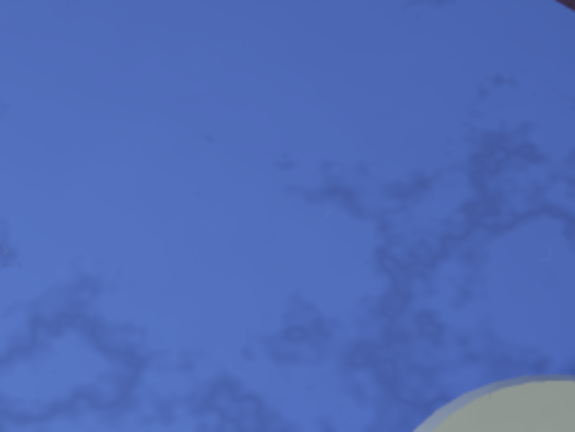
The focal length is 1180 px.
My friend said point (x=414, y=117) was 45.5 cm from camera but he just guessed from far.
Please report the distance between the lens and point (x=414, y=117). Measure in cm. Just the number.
34.9
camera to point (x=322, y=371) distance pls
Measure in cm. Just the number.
29.5
